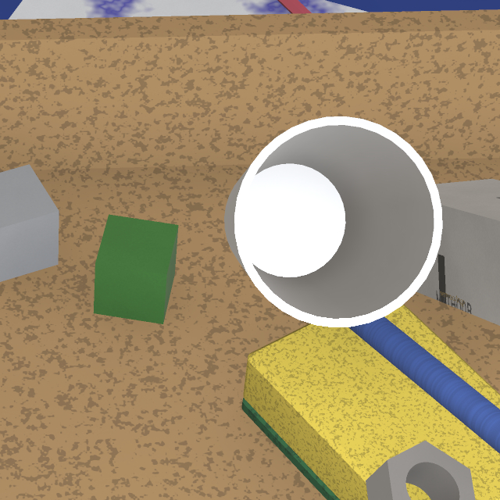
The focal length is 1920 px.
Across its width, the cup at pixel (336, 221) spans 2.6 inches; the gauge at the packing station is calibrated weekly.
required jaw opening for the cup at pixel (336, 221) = 2.6 inches
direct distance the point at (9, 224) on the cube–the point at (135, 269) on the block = 2 inches
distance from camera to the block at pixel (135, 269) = 27.3 inches
